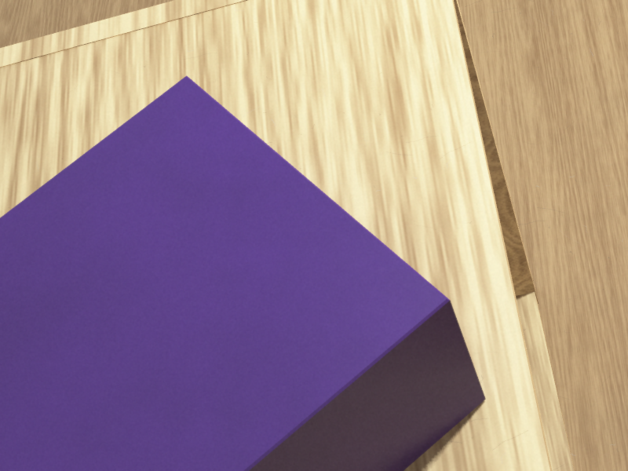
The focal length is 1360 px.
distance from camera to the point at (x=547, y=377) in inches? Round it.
35 inches

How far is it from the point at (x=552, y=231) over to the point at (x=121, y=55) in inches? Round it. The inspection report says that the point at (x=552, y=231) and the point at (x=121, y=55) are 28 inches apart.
28 inches

